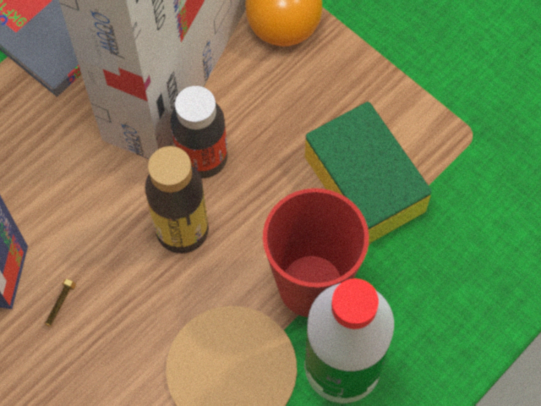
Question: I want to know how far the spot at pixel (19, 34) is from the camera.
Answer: 0.985 metres

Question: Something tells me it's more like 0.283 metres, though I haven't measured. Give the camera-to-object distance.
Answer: 0.985 metres

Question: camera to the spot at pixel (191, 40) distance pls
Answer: 0.894 metres

